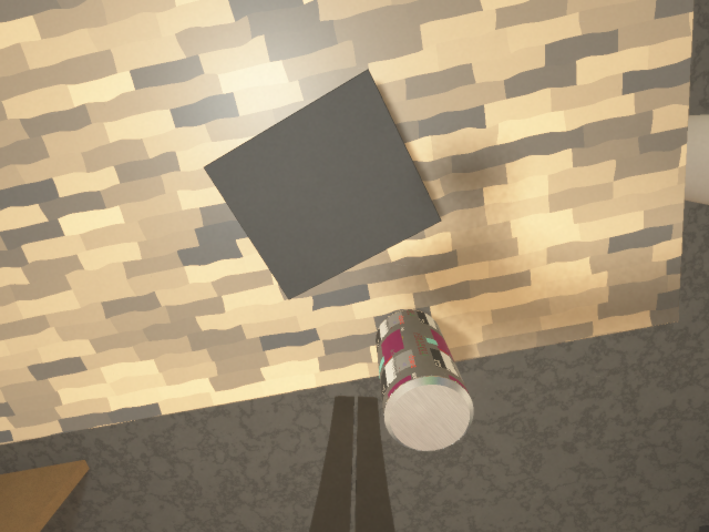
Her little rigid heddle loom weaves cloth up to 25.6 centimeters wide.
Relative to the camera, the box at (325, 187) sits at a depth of 30.4 centimeters.
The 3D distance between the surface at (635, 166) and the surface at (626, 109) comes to 5.1 centimeters.
